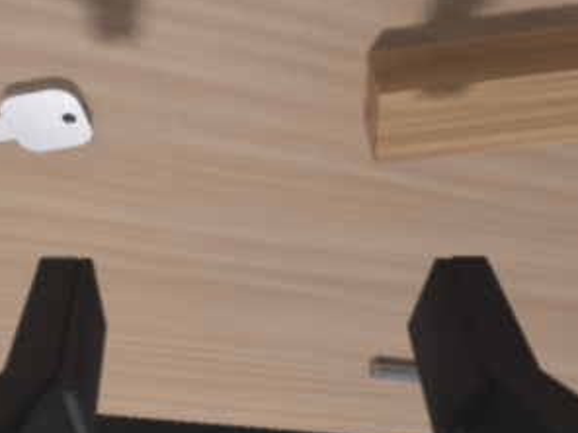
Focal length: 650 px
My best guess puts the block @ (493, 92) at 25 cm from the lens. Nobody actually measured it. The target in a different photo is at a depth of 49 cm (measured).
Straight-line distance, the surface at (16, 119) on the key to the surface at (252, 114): 6 cm.
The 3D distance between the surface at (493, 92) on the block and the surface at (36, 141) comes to 11 cm.
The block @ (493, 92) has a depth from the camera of 15 cm.
